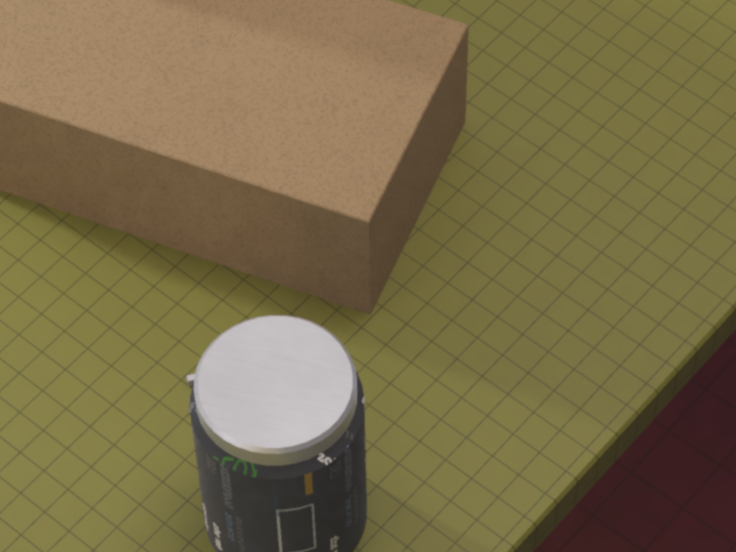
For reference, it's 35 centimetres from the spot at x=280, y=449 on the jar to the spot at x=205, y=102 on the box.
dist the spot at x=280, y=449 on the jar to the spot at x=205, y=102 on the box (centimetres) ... 35
